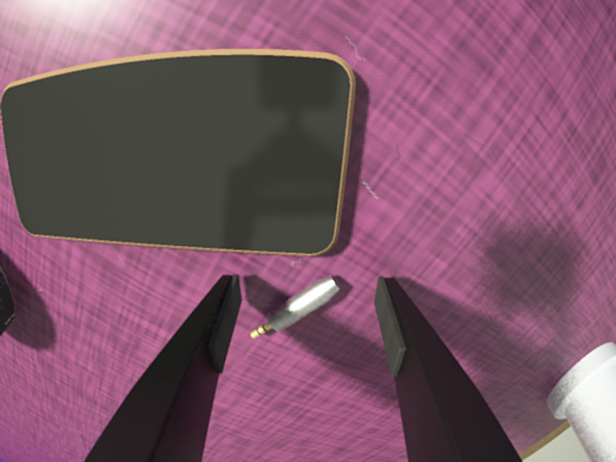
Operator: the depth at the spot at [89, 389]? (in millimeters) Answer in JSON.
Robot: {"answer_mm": 173}
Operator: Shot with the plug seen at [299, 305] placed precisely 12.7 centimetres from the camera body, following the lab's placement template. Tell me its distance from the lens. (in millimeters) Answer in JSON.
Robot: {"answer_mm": 127}
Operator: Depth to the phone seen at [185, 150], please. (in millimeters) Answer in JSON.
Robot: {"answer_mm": 98}
